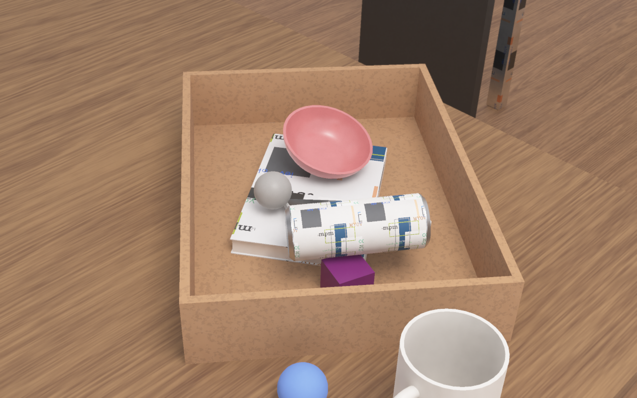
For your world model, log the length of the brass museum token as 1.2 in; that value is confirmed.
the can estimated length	5.3 in
